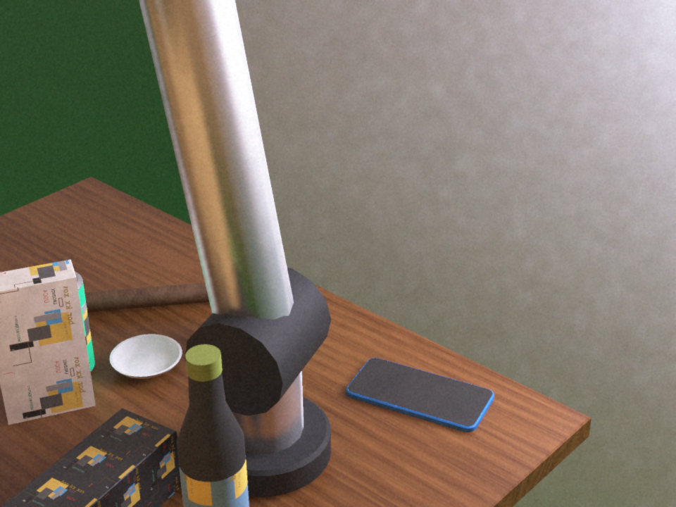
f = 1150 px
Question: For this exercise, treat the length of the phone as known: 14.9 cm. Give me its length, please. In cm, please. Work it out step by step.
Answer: Physical size = 14.9 cm (from the question)
There's nothing to calculate: the length is 14.9 cm.
